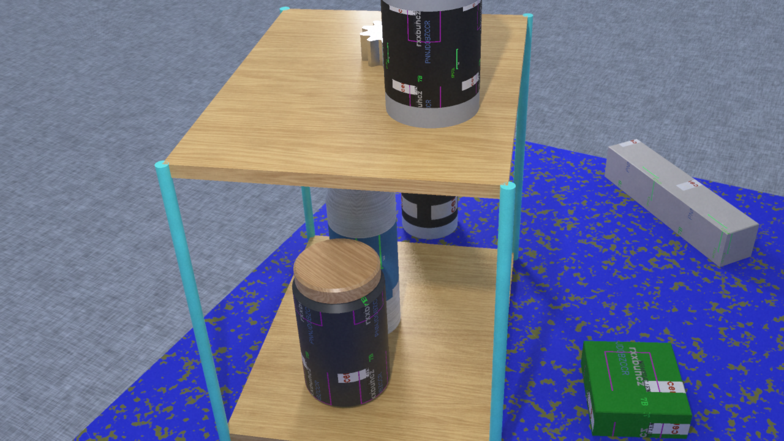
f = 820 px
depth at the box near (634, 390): 664 millimetres
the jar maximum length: 139 millimetres
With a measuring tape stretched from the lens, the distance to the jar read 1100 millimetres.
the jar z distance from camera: 1100 millimetres
